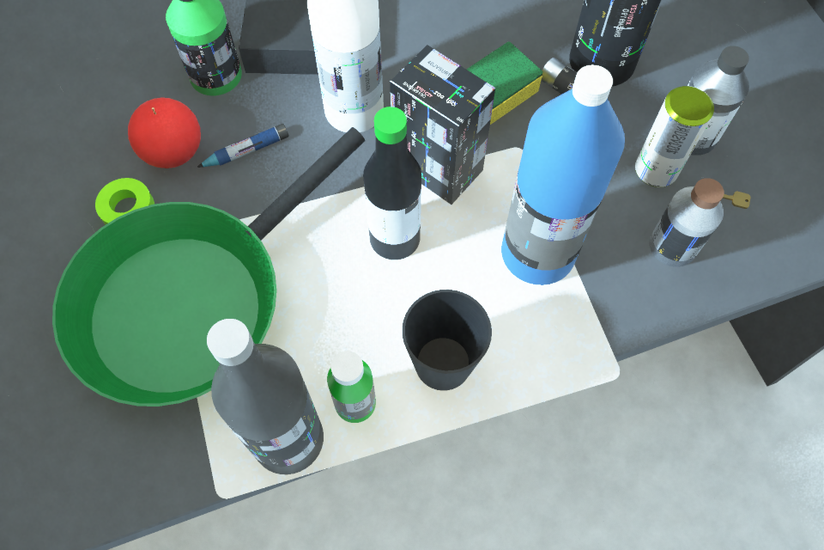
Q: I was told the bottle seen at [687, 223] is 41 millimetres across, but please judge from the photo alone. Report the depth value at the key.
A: Looks like 954 millimetres.
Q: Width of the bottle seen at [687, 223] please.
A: I'd estimate 55 millimetres.
